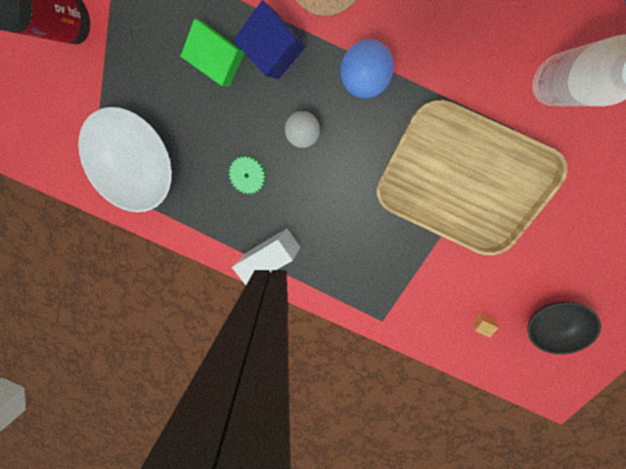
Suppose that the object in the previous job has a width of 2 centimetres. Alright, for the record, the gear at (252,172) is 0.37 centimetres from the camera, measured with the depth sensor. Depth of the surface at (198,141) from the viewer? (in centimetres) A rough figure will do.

44 centimetres

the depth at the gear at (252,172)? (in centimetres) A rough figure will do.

0.37 centimetres can't be right. It looks like about 43 centimetres.

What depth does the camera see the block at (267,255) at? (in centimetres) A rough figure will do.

44 centimetres

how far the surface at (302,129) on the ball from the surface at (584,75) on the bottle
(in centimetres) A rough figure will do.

26 centimetres

